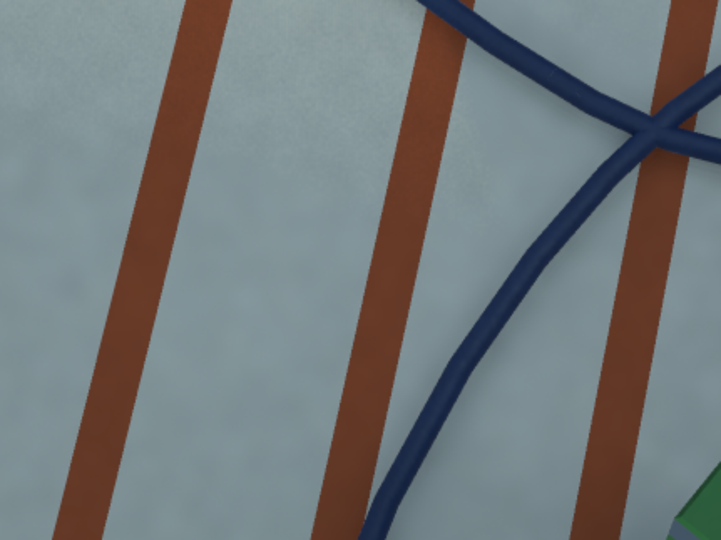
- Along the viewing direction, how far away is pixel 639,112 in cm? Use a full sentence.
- Pixel 639,112 has a depth from the camera of 58.2 centimetres.
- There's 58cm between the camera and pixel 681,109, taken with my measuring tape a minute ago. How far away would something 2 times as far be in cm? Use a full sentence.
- It works out to 116 centimetres.
